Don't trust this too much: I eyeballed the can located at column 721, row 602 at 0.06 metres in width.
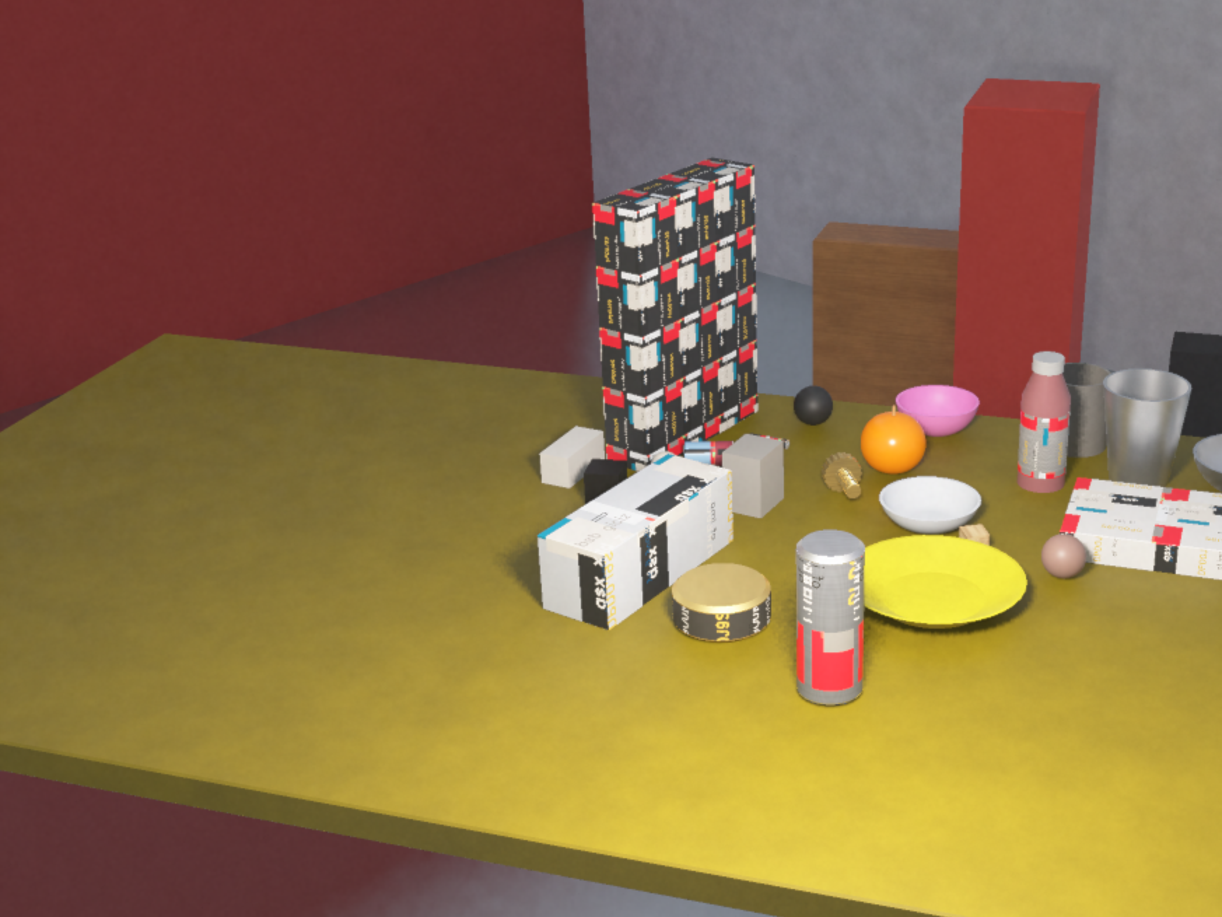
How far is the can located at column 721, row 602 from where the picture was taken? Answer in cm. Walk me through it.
True size ≈ 8.3 cm
Endpoints: (672, 602), (770, 602)
Size in the image = 770 − 672 = 98 px
Focal length ≈ 1730 px
Depth = focal length × true size / size in the image = 1730 × 8.3 / 98 = 146.5 cm
